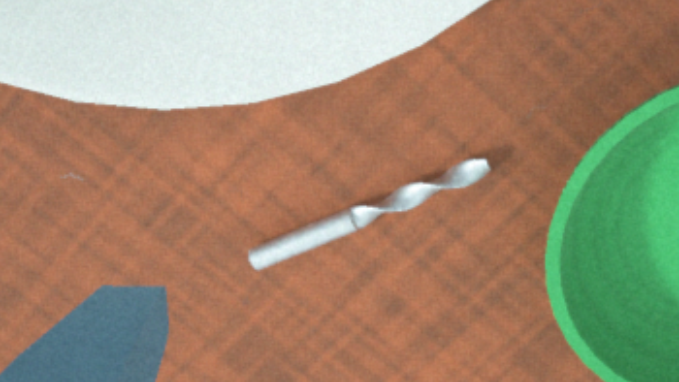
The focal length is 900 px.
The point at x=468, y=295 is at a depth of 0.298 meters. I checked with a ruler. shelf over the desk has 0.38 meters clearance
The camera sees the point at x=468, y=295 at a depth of 0.298 meters.
